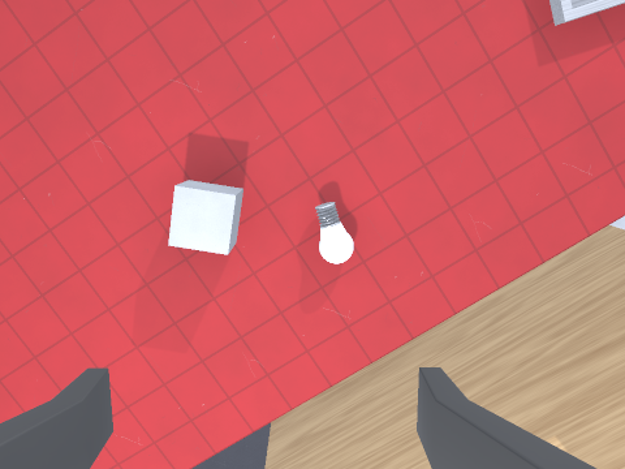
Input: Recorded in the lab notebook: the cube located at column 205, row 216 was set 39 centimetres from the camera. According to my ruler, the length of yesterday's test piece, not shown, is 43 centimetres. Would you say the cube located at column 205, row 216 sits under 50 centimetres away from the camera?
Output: yes
